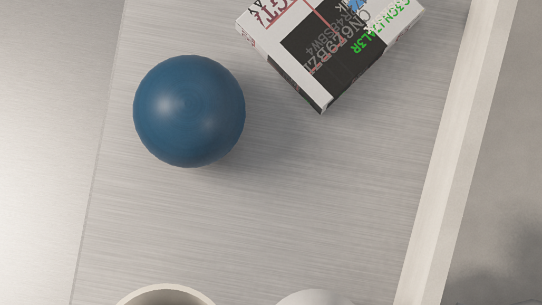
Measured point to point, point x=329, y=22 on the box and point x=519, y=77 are 12.3 cm apart.
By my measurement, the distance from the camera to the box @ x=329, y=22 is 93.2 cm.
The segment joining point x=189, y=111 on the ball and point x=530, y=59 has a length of 20.1 cm.
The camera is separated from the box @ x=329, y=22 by 93.2 cm.
